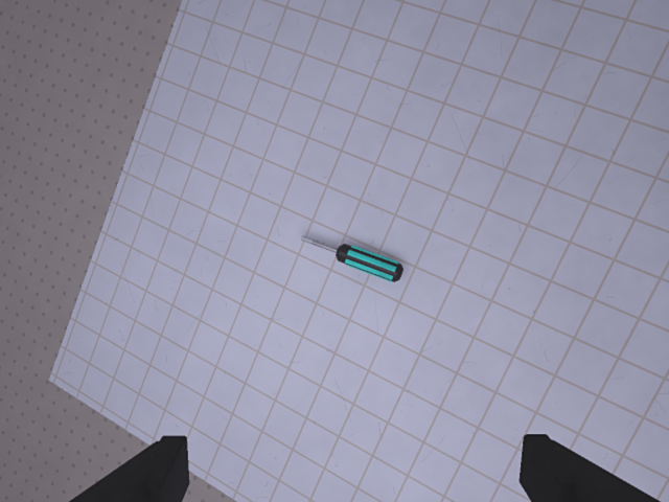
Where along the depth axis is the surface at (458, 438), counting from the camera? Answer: Approximately 35.2cm.
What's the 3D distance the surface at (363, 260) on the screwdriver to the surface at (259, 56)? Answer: Straight line: 20.1cm.
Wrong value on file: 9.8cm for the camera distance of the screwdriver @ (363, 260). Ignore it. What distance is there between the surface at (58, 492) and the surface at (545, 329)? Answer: My estimate is 179.8cm.
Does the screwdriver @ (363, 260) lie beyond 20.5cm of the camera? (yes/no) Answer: yes
